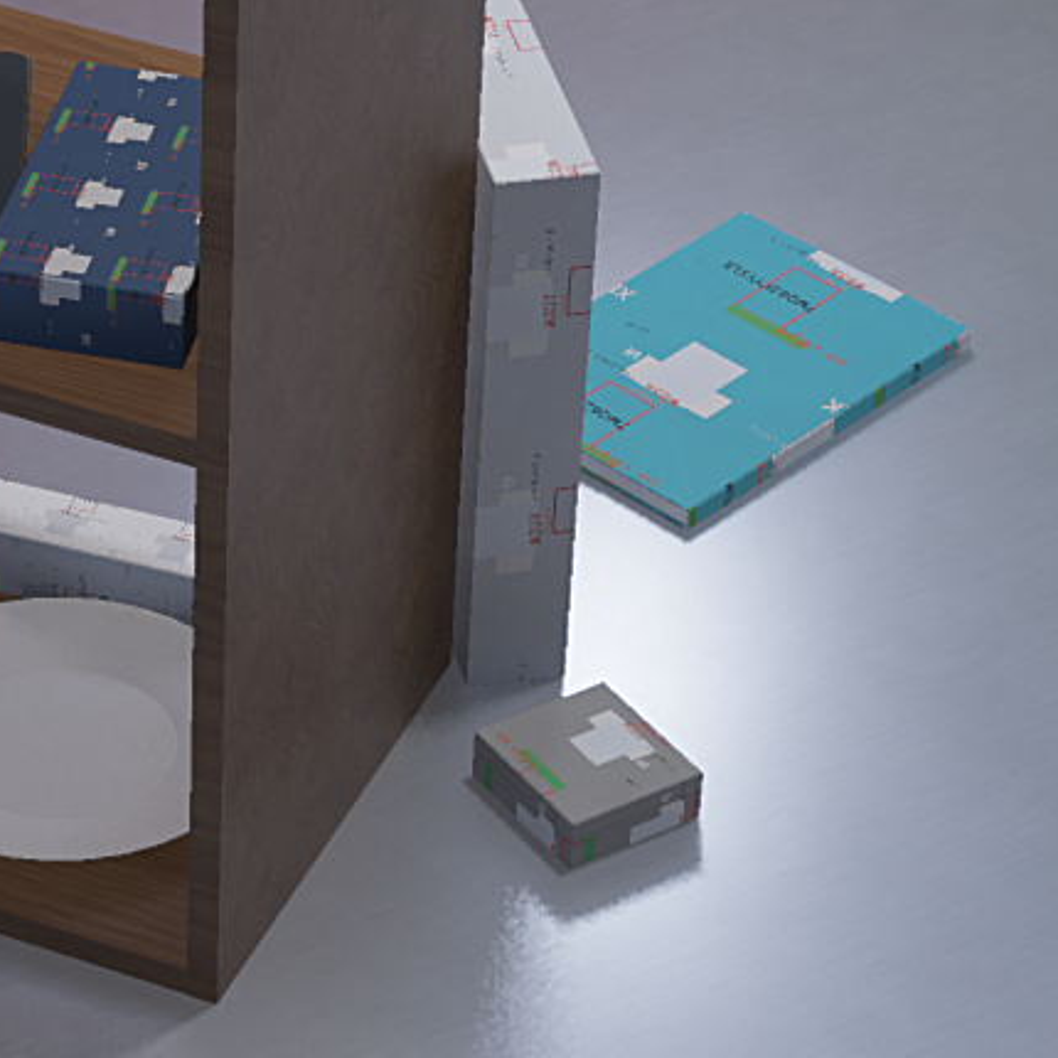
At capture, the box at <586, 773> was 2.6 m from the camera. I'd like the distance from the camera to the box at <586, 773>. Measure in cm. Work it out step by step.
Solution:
Depth ≈ 260.0 cm (given)
Answer: 260.0 cm
